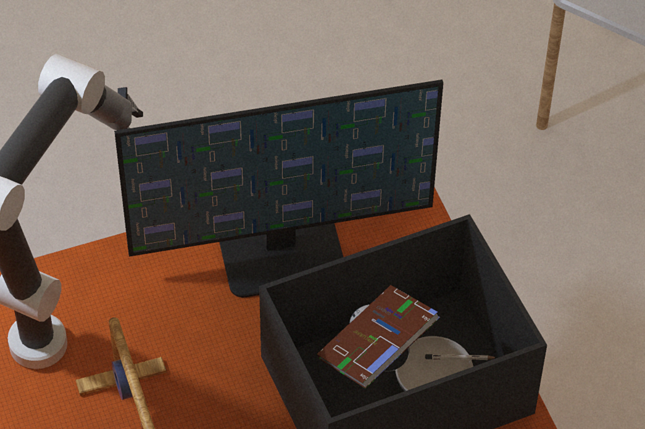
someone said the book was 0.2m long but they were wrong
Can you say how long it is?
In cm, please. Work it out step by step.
Distance: about 346.7 cm
Opposite edges: (340, 372), (416, 299)
Size in pixels = sqrt((416 - 340)^2 + (372 - 299)^2) = 105 px
Focal length: about 2040 px
Actual size = distance * size in pixels / focal length = 346.7 * 105 / 2040 = 17.8 cm
